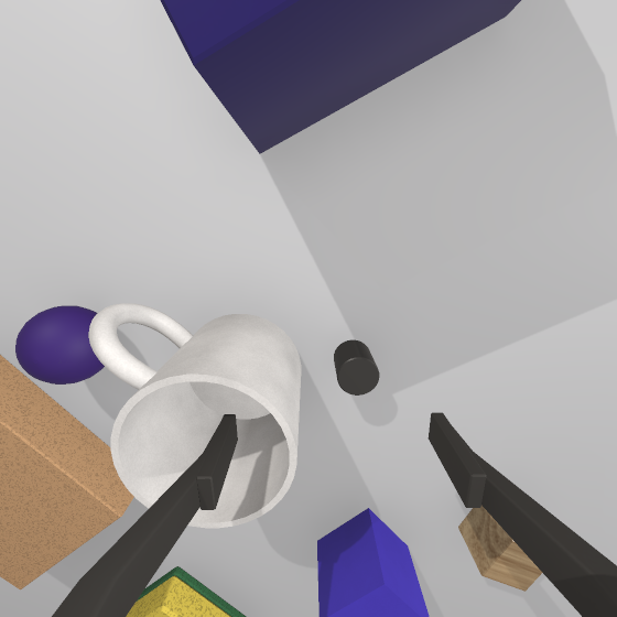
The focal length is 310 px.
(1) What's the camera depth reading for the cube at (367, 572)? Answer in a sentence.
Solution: The camera is separated from the cube at (367, 572) by 19.3 centimeters.
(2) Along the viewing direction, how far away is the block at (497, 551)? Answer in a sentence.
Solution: The block at (497, 551) has a depth from the camera of 19.9 centimeters.
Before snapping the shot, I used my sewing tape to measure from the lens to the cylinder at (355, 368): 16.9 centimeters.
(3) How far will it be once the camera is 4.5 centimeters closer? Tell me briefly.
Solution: That would be 12.4 centimeters.
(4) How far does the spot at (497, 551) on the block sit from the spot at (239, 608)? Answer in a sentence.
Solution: Taking depth into account, the spot at (497, 551) on the block and the spot at (239, 608) are 21.2 centimeters apart.
